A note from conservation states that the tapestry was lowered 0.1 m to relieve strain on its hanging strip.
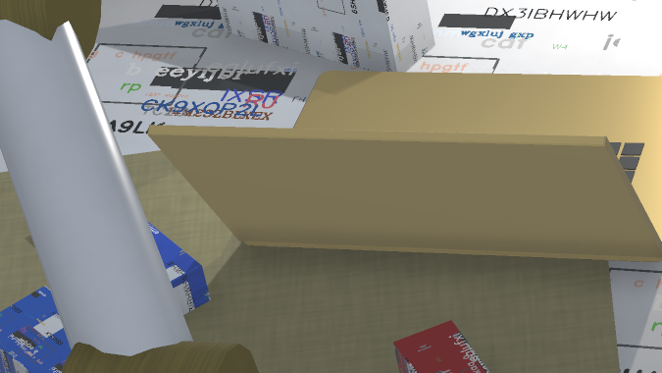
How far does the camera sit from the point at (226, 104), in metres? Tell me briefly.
The point at (226, 104) is at a depth of 2.53 m.

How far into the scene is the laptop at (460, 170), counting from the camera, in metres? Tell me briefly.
The z-distance from the camera to the laptop at (460, 170) is 2.13 m.

